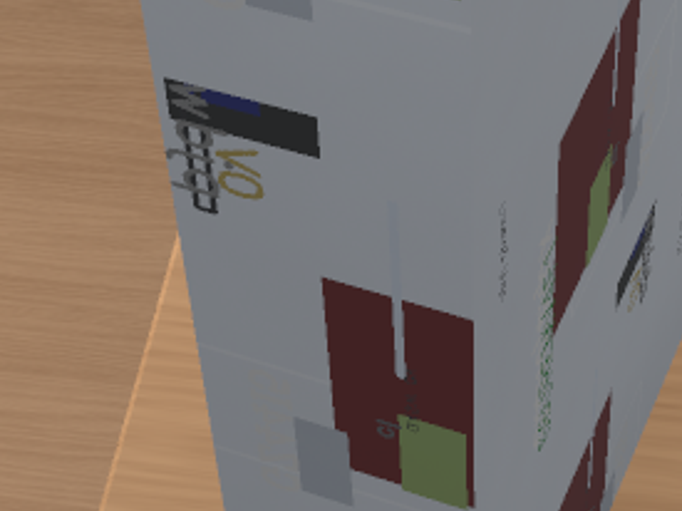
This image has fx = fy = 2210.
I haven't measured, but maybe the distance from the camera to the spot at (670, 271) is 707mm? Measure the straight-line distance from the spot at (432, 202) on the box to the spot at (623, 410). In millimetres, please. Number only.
213
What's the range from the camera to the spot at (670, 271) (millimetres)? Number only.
571
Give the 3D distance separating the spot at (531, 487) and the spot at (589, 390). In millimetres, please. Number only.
41
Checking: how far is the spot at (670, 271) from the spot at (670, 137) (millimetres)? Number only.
64
